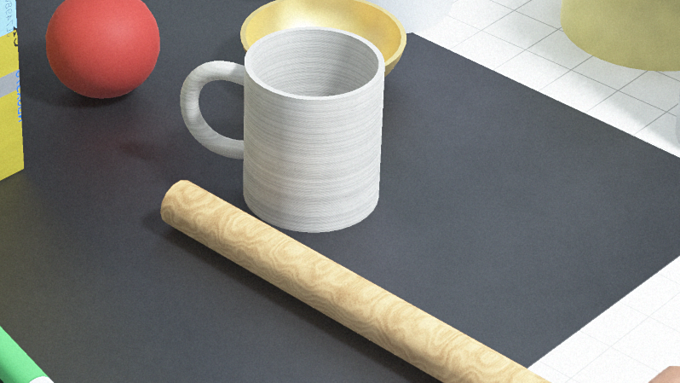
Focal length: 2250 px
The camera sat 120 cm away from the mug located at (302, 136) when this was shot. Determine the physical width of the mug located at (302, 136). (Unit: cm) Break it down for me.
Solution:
Depth ≈ 120.0 cm (as stated)
Endpoints: (184, 123), (381, 132)
Apparent span = sqrt((381 - 184)^2 + (132 - 123)^2) = 197 px
True span = depth * apparent span / focal length = 120.0 * 197 / 2250 = 10.5 cm
